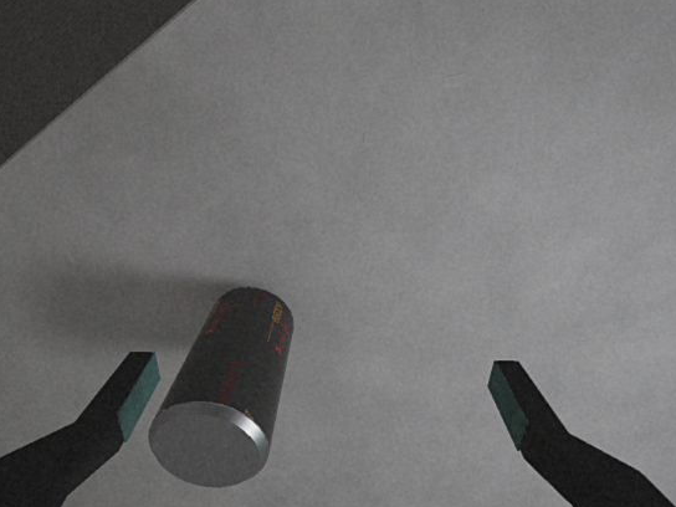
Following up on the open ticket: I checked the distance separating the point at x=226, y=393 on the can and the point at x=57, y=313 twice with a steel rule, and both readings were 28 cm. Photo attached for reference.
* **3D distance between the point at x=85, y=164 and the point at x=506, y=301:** 43.2 cm.
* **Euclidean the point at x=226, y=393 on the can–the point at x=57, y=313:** 28 cm.
